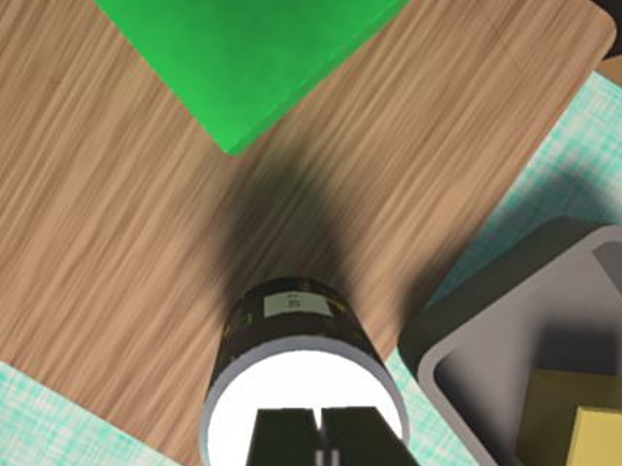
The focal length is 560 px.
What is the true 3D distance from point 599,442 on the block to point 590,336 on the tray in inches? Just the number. 2.5
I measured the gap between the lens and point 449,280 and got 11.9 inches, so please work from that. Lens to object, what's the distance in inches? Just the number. 11.9
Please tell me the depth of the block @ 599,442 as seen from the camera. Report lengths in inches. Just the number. 10.3
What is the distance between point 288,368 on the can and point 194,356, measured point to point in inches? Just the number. 4.9
